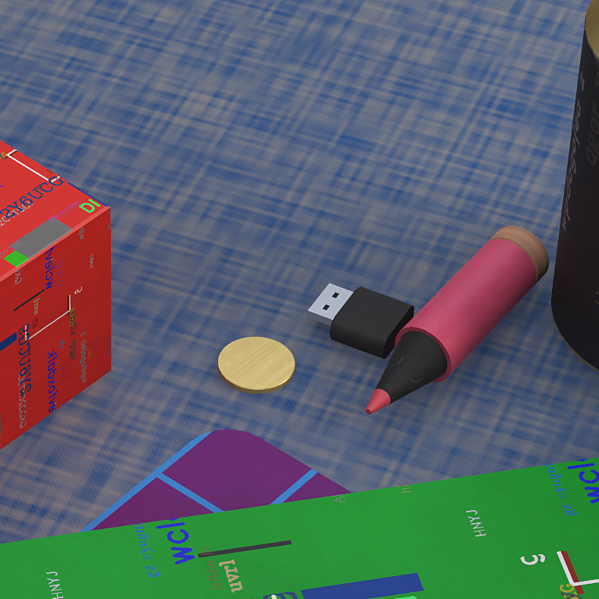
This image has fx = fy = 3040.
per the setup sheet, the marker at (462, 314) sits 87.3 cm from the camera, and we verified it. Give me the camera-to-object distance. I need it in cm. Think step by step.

Depth ≈ 87.3 cm (your figure)
No estimate is needed, so the answer is 87.3 cm.
